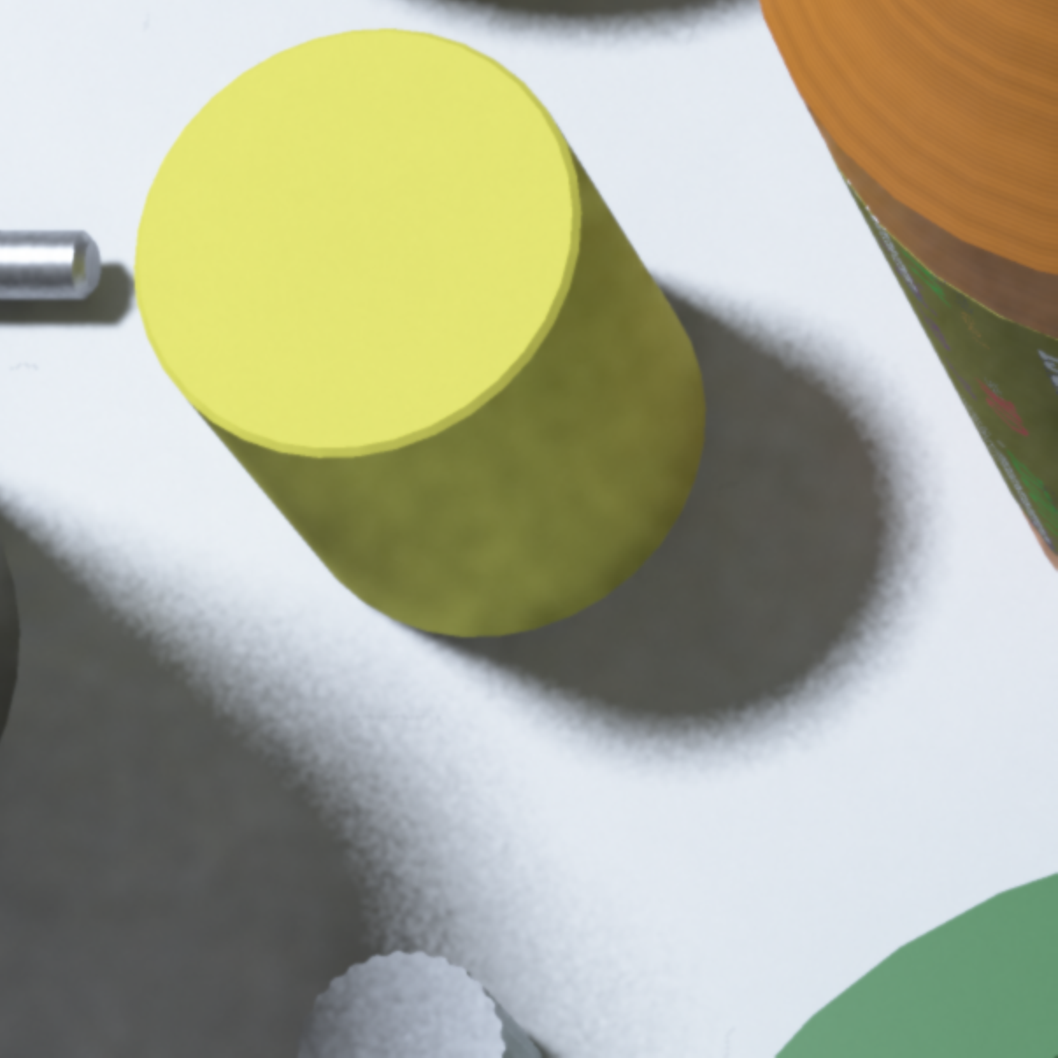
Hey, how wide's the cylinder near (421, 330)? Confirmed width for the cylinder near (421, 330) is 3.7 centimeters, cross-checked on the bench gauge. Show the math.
True span = 3.7 cm, as given
There's nothing to calculate: the width is 3.7 cm.
